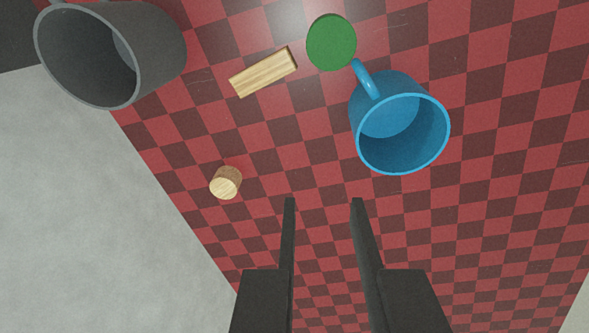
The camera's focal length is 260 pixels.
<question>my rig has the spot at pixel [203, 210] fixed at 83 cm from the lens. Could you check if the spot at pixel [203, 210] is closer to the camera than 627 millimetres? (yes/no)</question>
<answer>No.</answer>
